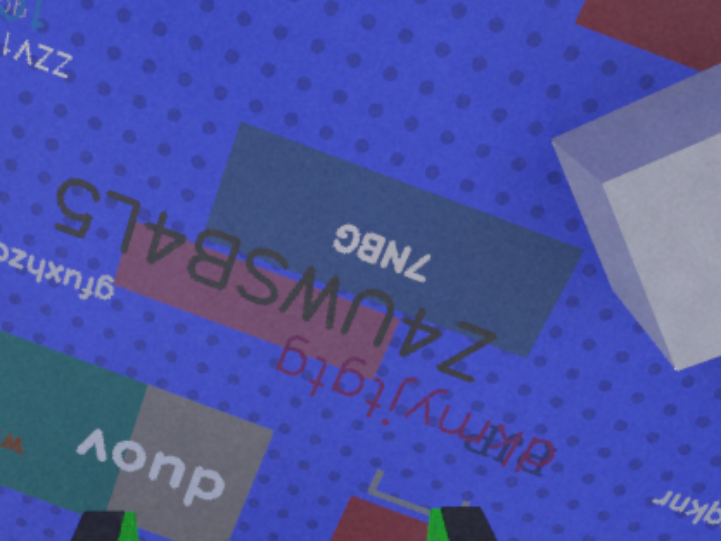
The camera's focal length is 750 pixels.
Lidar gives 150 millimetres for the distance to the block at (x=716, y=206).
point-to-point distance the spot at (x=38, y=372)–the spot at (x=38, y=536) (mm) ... 61
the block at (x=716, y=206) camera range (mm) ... 150
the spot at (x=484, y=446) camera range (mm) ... 222
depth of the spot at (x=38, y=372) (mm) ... 216
